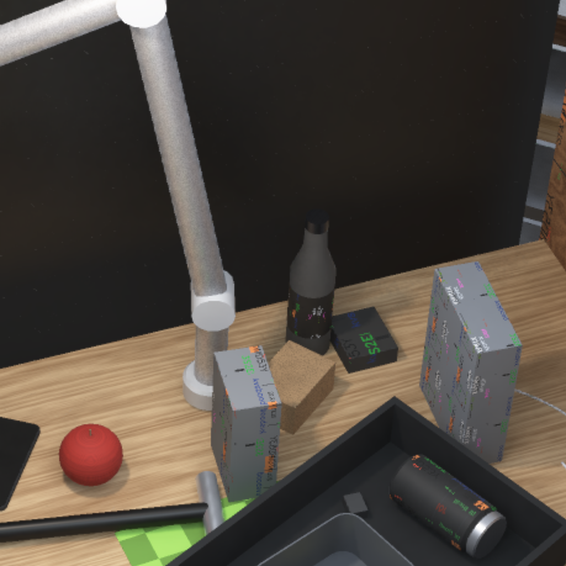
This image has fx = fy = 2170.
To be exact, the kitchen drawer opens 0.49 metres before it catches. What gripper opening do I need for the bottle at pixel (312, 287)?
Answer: Maybe 0.06 metres.
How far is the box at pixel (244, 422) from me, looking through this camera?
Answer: Maybe 2.63 metres.
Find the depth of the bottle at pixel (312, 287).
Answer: 2.82 metres from the camera.
